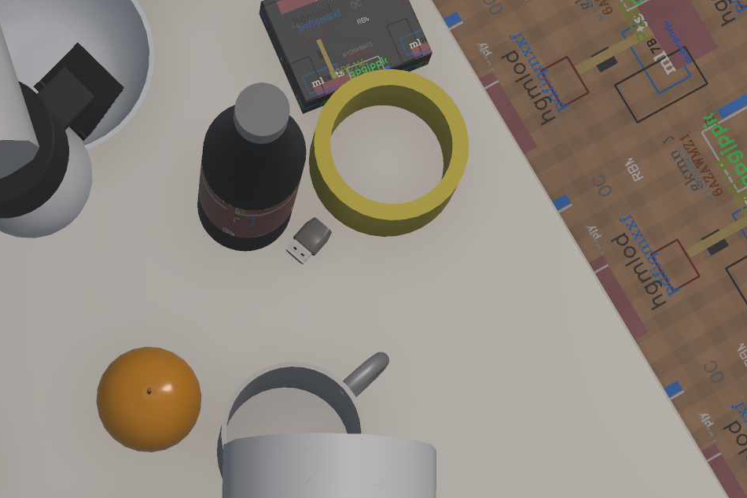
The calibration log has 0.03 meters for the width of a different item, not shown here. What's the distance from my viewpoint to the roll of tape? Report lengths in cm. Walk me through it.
Physical size ≈ 9.5 cm
Edges: (318, 118), (456, 187)
Size in the image = √((456 - 318)² + (187 - 118)²) = 154 px
Focal length ≈ 2520 px
Distance from the camera = focal length · physical size / size in the image = 2520 · 9.5 / 154 = 155.5 cm
